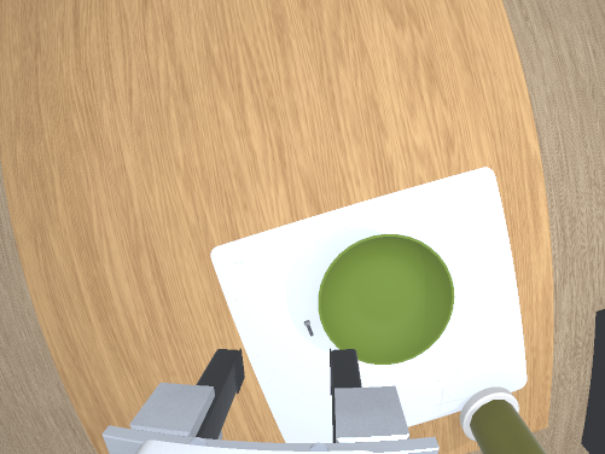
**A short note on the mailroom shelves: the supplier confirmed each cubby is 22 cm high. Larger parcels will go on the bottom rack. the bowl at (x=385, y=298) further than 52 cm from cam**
no

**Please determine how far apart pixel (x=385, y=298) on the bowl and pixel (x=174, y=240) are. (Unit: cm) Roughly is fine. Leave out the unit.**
28

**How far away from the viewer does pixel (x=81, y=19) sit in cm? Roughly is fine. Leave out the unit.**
44

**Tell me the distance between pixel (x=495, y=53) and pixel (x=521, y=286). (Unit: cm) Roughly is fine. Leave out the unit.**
31

